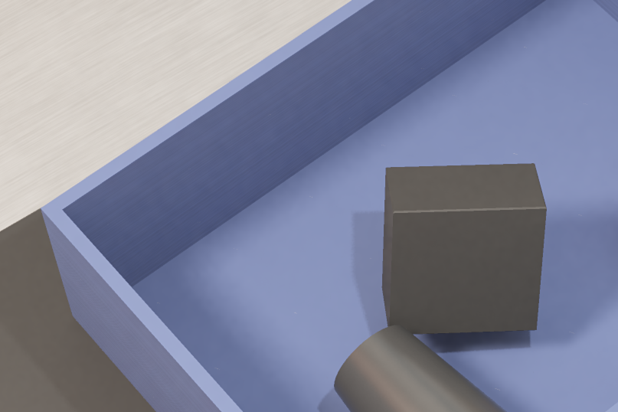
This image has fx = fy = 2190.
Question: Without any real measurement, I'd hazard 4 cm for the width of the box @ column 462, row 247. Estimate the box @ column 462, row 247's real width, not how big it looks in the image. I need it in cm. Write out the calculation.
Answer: Distance: about 121.9 cm
Edges: (382, 251), (542, 246)
Size in pixels = sqrt((542 - 382)^2 + (251 - 246)^2) = 160 px
True size = distance * size in pixels / focal length = 121.9 * 160 / 2190 = 8.9 cm
